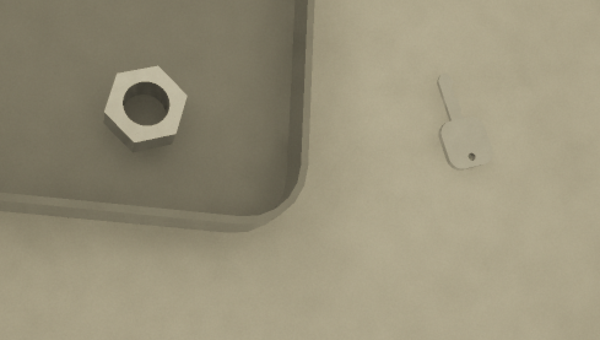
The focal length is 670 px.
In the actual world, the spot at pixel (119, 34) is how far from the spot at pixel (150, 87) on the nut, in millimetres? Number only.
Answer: 34
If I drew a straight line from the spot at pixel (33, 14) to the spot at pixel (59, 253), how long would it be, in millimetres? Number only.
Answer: 111
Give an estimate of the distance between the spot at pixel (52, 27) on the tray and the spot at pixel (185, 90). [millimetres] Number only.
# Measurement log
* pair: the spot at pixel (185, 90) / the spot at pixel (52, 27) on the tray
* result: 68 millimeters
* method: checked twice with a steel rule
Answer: 68
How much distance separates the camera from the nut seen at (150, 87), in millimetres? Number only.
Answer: 298
